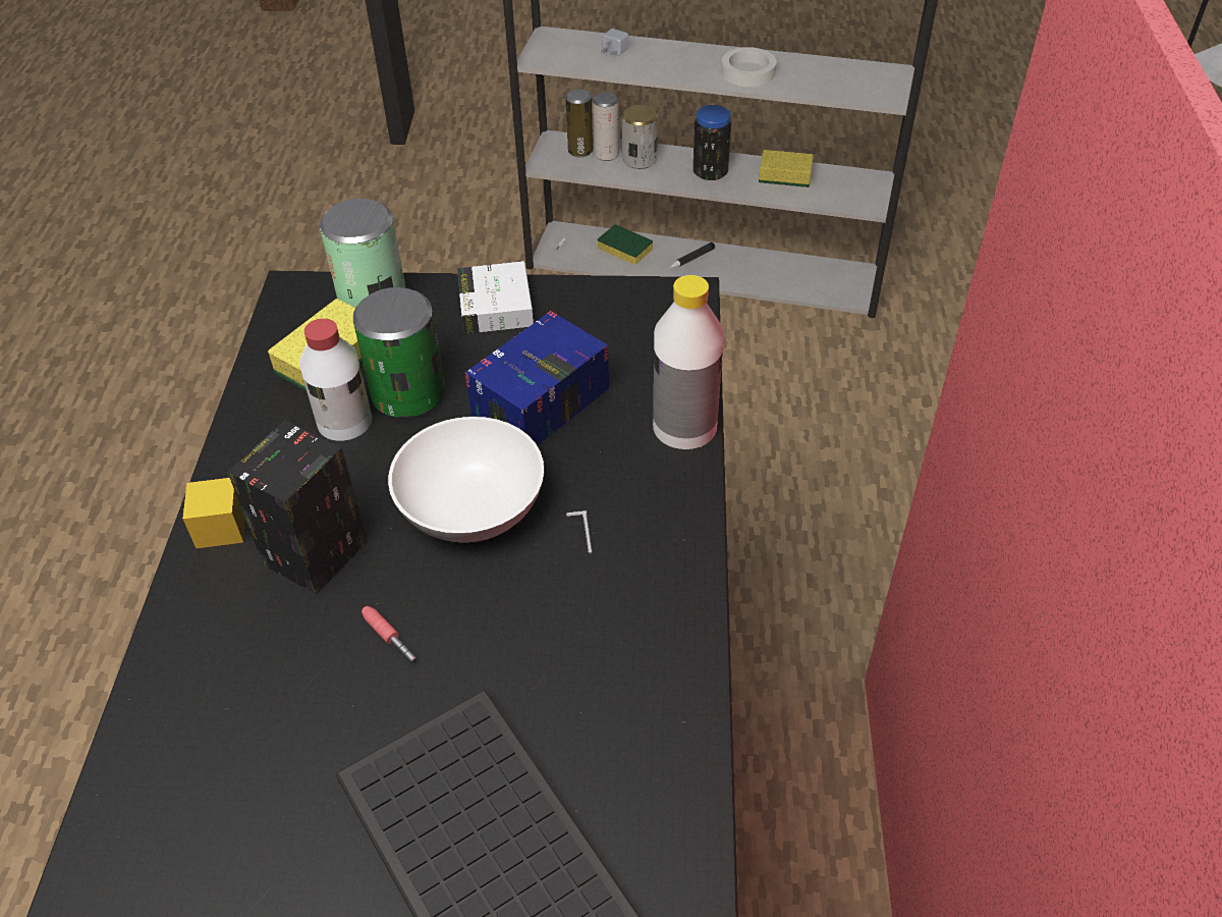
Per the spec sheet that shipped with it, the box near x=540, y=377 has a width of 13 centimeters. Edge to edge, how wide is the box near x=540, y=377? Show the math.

Actual size ≈ 13.0 cm (your figure)
Answer: 13.0 cm
